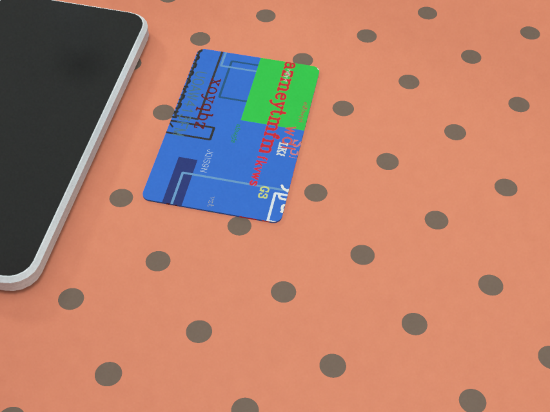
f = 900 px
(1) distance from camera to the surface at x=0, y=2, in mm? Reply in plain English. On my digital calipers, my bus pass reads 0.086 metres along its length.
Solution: It's 397 mm away.
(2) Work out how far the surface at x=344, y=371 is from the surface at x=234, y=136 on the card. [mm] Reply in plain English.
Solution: Around 111 mm.
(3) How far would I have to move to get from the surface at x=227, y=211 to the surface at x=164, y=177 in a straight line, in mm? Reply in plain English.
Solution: Close to 29 mm.
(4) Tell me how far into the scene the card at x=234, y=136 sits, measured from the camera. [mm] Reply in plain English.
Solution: It's about 360 mm away.
